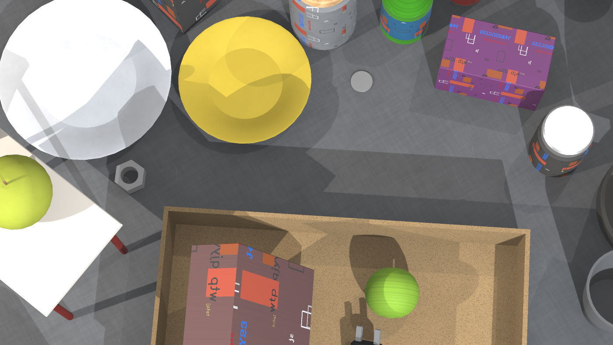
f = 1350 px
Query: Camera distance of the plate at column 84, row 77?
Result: 1.6 m.
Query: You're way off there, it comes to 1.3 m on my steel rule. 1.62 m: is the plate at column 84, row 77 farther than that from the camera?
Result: No.
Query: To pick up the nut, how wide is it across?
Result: 0.03 m.
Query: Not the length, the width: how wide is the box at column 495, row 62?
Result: 0.1 m.
